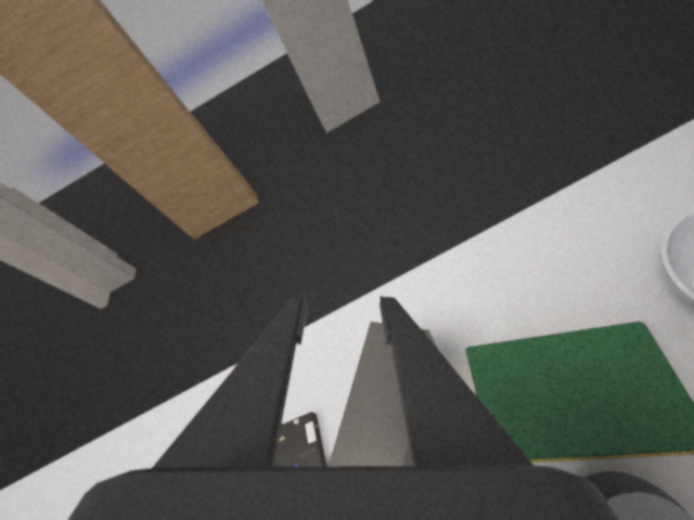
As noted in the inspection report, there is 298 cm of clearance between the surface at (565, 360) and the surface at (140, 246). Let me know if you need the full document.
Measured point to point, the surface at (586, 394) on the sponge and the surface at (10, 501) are 59 cm apart.
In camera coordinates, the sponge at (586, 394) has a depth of 21 cm.
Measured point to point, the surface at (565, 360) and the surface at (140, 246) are 298 cm apart.
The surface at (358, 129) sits 240 cm from the camera.
